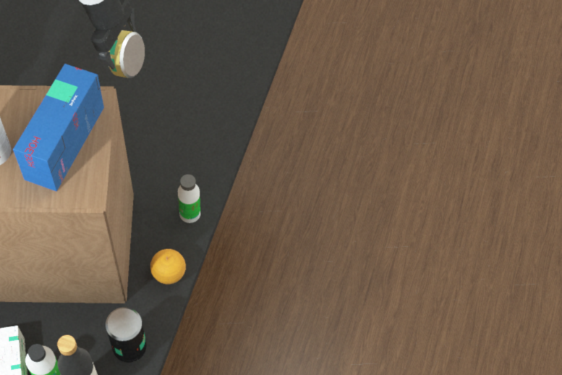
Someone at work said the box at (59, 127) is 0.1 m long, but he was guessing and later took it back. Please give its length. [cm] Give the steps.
Depth ≈ 146.4 cm
Endpoints: (28, 181), (90, 72)
Span in pixels = √((90 − 28)² + (181 − 72)²) = 125 px
Focal length ≈ 900 px
Real span = depth × span in pixels ÷ focal length = 146.4 × 125 ÷ 900 = 20.3 cm
